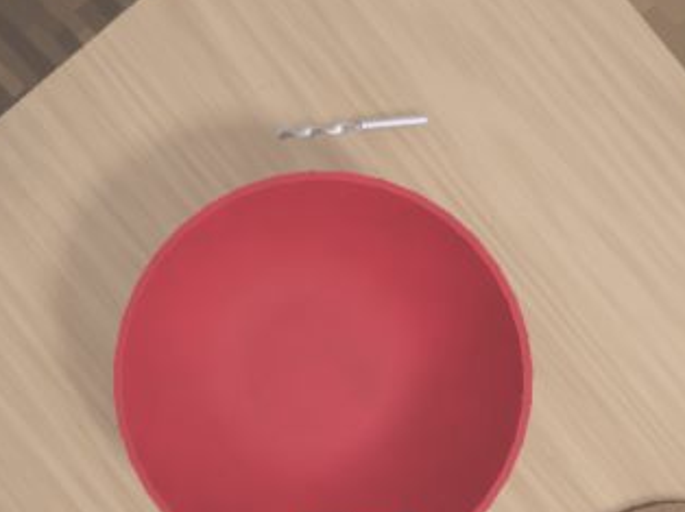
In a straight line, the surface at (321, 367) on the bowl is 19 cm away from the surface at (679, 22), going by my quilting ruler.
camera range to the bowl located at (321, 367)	25.9 cm
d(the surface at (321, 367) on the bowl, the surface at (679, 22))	19 cm
